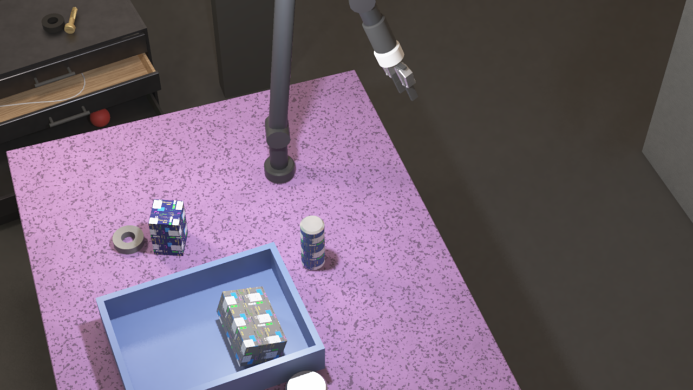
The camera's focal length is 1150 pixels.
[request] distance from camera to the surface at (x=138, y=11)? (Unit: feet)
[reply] The surface at (x=138, y=11) sits about 13.4 feet away.
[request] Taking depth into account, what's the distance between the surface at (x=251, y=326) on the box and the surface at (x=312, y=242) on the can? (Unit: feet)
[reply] 0.8 feet
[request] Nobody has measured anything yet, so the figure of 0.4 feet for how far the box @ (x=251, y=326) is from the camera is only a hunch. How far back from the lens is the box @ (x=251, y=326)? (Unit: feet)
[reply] Estimated at 7.8 feet.
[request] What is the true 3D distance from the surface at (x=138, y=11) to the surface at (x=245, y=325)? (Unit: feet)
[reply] They're about 6.7 feet apart.
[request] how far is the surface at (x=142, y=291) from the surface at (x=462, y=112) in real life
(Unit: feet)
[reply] They're about 5.4 feet apart.
